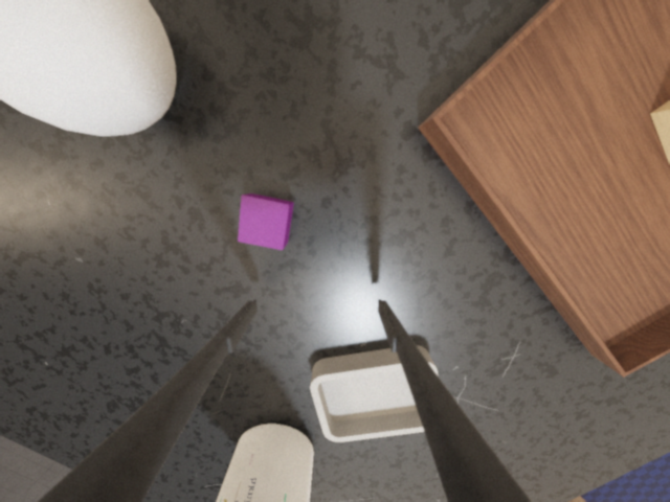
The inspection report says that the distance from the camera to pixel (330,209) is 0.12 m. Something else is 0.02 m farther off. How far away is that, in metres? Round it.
0.14 m.

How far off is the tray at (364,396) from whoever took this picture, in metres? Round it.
~0.16 m.

